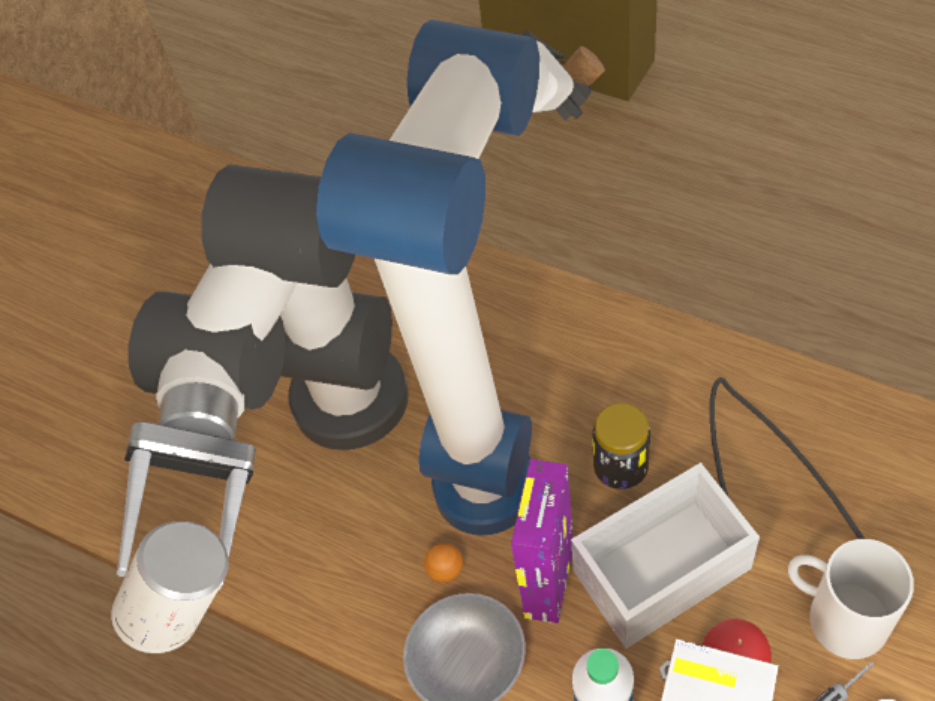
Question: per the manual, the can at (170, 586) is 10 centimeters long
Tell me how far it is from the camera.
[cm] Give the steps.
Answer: Physical size = 10.0 cm (as stated)
Edges: (138, 649), (200, 524)
Size in the image = sqrt((200 - 138)**2 + (649 - 524)**2) = 140 px
Focal length ~ 1080 px
Depth = focal length * physical size / size in the image = 1080 * 10.0 / 140 = 77.1 cm
